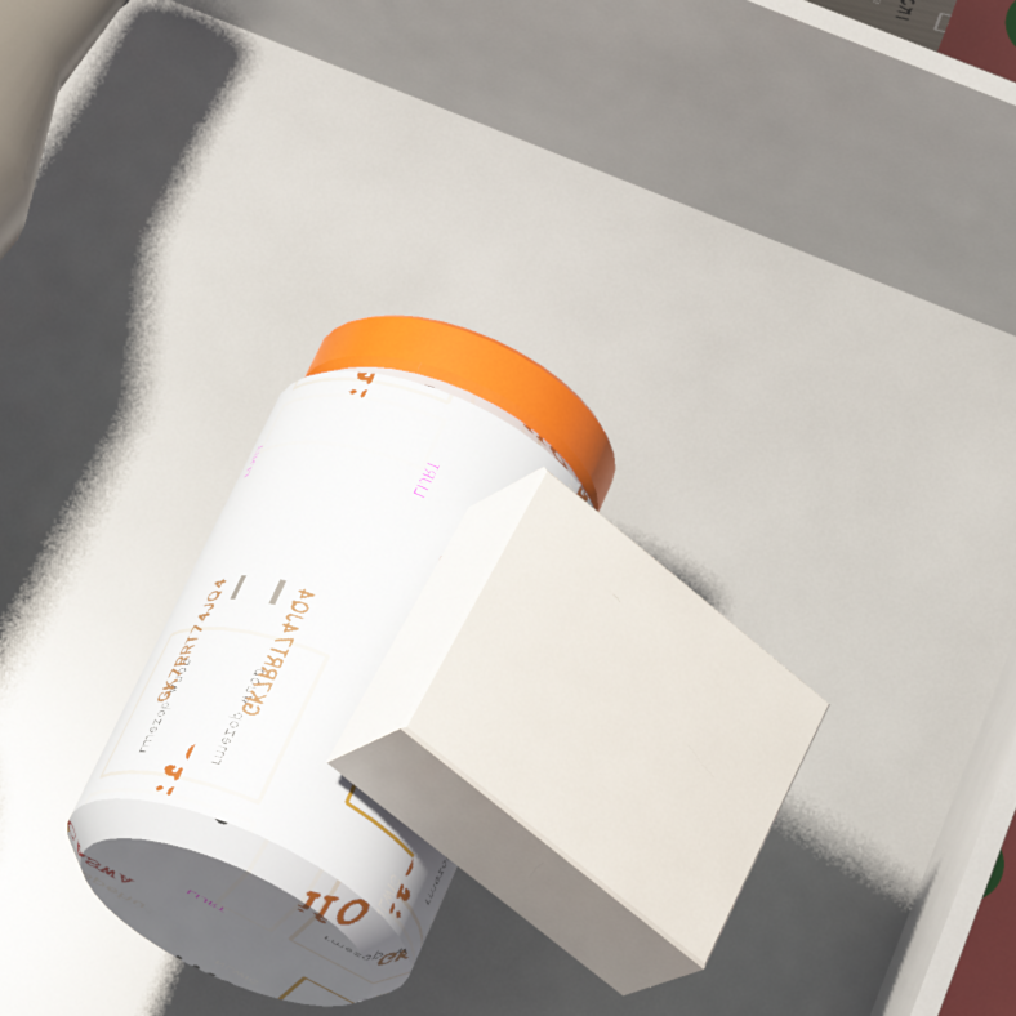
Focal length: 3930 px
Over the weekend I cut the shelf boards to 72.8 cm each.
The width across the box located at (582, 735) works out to 9 cm.
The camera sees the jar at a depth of 83 cm.
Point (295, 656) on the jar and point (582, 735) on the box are 6.5 cm apart.
